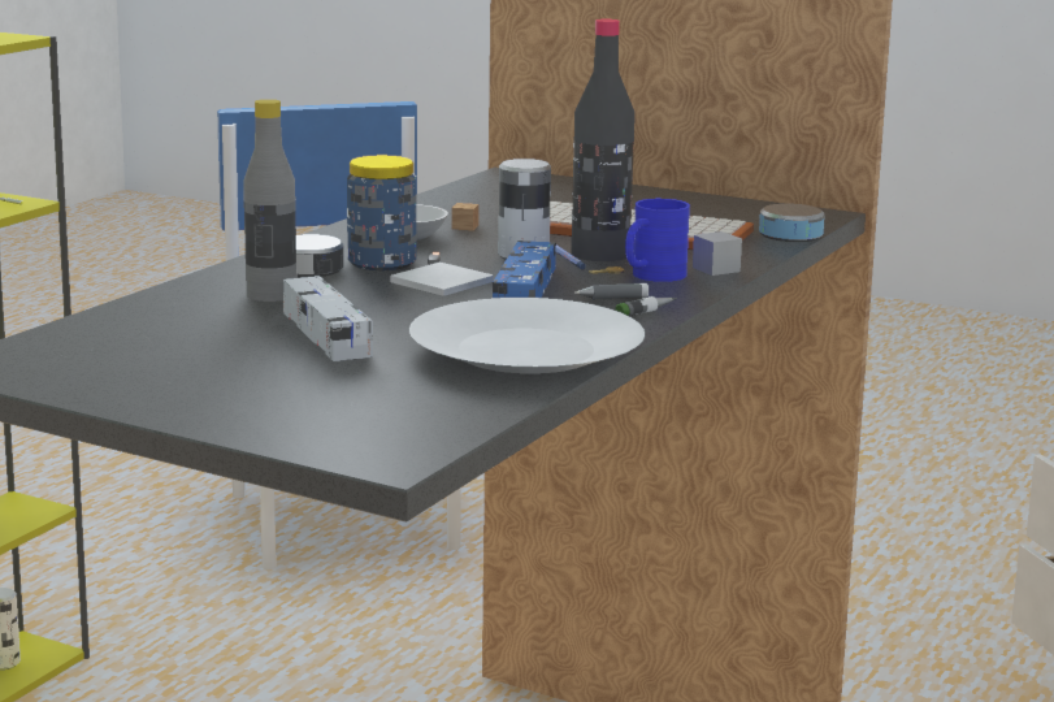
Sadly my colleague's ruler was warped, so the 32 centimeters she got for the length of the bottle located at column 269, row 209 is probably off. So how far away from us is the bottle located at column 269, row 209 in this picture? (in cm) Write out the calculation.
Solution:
Real size ≈ 23.5 cm
Edges: (267, 99), (272, 300)
Apparent size = √((272 − 267)² + (300 − 99)²) = 201 px
Focal length ≈ 1770 px
Distance from the camera = focal length × real size ÷ apparent size = 1770 × 23.5 ÷ 201 = 206.9 cm
